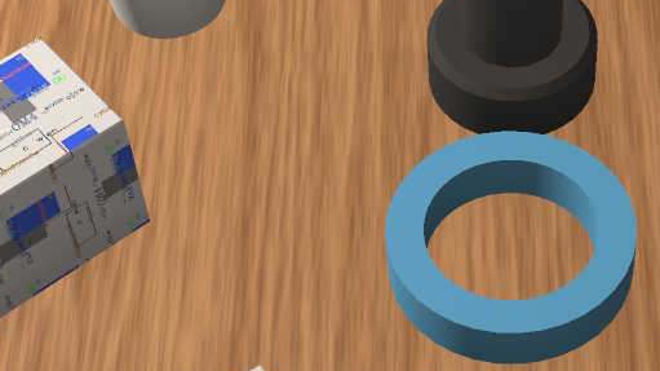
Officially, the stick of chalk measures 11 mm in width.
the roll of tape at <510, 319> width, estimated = 107 mm
